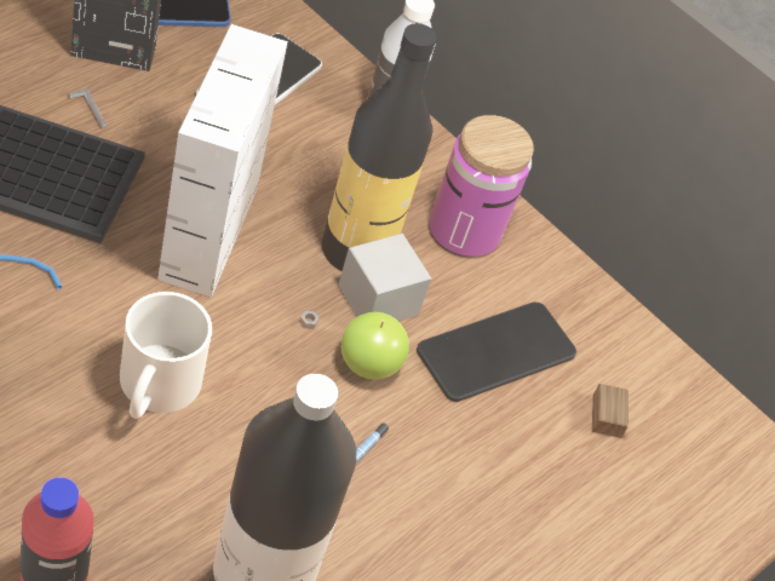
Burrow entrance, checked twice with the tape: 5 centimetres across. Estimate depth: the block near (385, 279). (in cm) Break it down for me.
True size ~ 9.0 cm
Opposite edges: (343, 292), (425, 269)
Size in the image = sqrt((425 - 343)**2 + (292 - 269)**2) = 85 px
Focal length ~ 1540 px
Distance = focal length * true size / size in the image = 1540 * 9.0 / 85 = 163.1 cm
